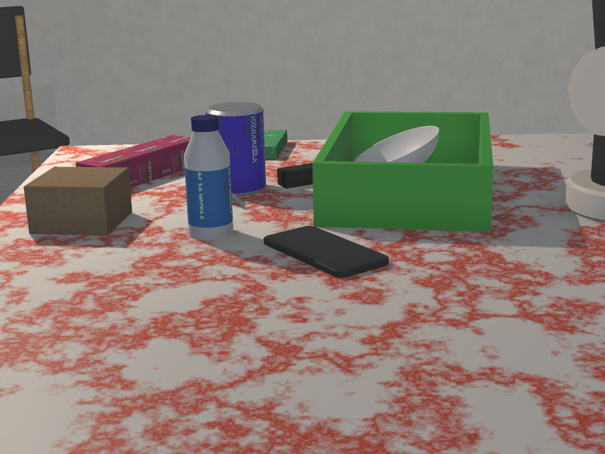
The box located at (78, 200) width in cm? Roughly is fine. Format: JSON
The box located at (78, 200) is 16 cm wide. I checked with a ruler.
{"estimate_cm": 16}
